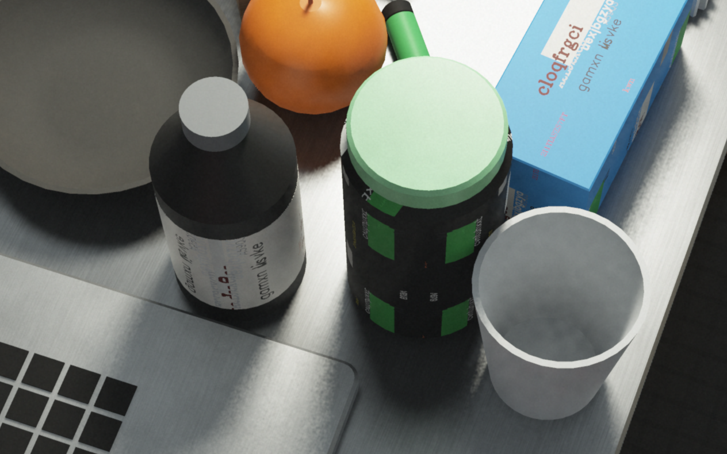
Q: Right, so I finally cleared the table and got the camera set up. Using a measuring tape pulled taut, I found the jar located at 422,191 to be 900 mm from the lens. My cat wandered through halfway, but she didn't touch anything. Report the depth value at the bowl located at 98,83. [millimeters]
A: 1133 mm
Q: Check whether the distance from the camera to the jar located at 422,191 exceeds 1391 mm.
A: No
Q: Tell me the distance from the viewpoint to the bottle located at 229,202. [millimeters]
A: 946 mm
